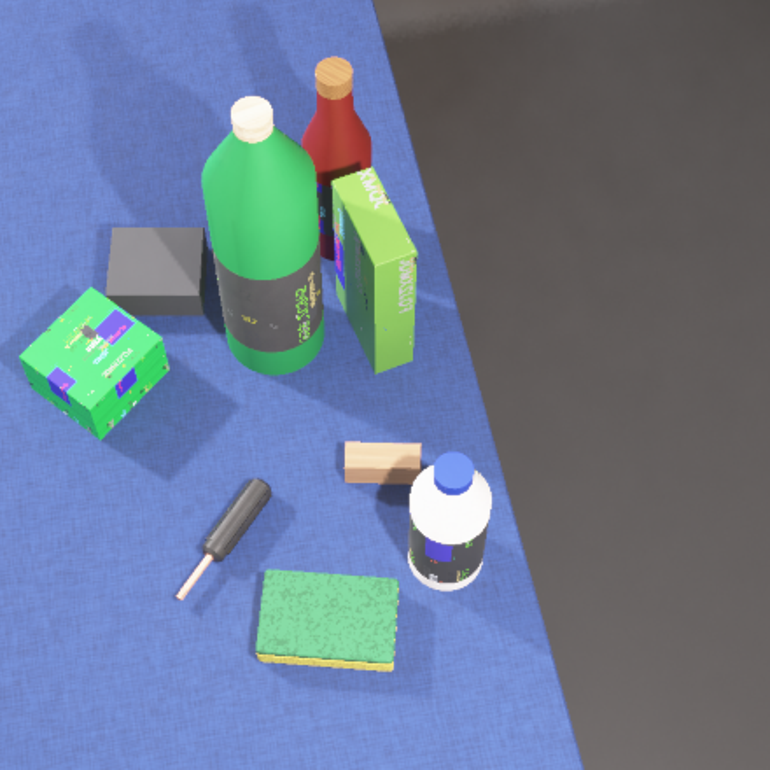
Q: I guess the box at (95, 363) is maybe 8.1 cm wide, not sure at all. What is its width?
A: 10.1 cm
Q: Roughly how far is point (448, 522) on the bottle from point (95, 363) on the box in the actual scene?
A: 34.8 cm
